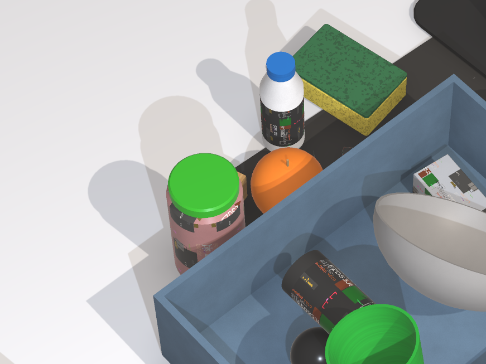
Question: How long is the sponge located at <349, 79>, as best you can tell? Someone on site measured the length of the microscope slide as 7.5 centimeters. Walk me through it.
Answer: Depth ~ 214.1 cm
Edge pixels: (299, 49), (392, 108)
Span in pixels = sqrt((392 - 299)**2 + (108 - 49)**2) = 110 px
Focal length ~ 1950 px
True span = depth * span in pixels / focal length = 214.1 * 110 / 1950 = 12.1 cm
